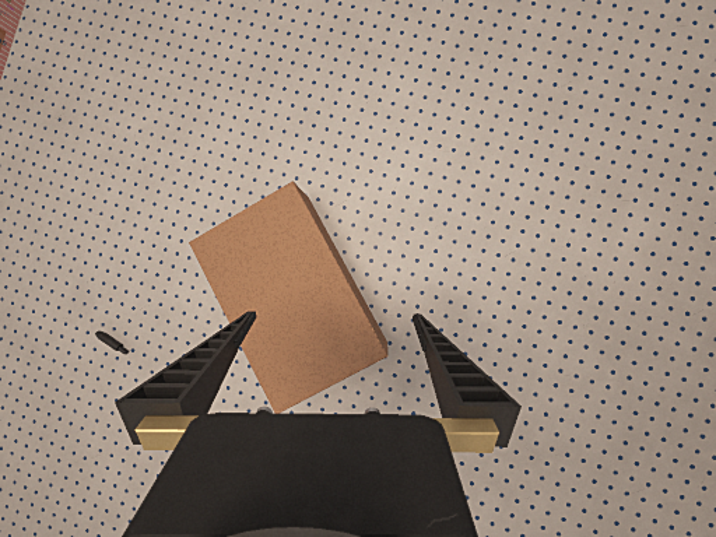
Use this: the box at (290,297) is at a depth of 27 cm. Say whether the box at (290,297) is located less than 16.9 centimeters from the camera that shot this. Nope.
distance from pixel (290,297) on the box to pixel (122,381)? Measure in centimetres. It comes to 26.4 centimeters.
